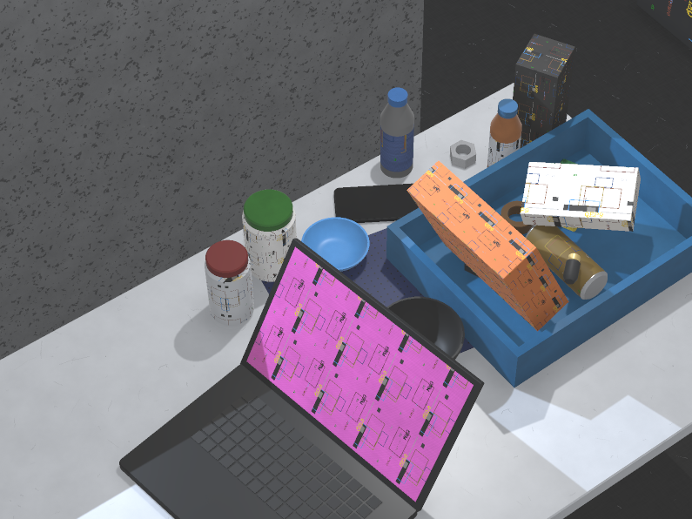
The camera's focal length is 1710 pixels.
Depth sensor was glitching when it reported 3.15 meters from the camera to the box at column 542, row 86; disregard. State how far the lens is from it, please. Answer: around 2.6 meters
